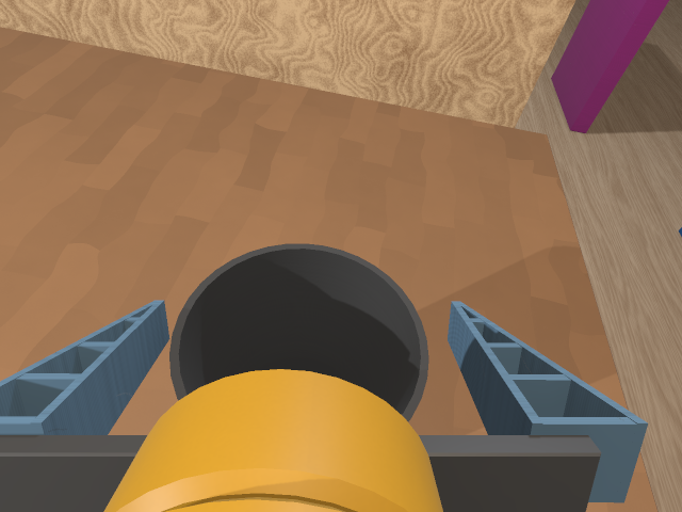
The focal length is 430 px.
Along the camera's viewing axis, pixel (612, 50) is 1612 mm out.
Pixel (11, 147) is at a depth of 352 mm.
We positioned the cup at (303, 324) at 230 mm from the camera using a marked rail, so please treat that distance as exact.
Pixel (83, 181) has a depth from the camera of 361 mm.
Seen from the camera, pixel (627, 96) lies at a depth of 2284 mm.
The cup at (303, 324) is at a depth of 230 mm.
